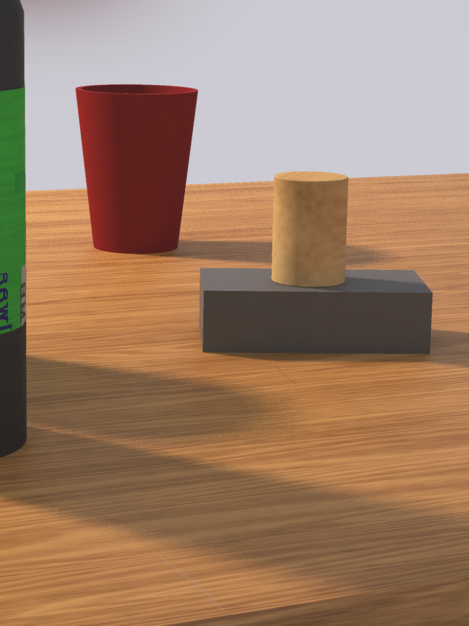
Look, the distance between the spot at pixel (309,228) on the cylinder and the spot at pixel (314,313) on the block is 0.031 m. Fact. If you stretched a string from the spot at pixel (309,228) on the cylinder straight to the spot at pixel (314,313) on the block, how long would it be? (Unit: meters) 0.031
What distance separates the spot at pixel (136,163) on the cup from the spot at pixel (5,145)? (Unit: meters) 0.328
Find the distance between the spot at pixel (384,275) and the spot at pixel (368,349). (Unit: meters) 0.04
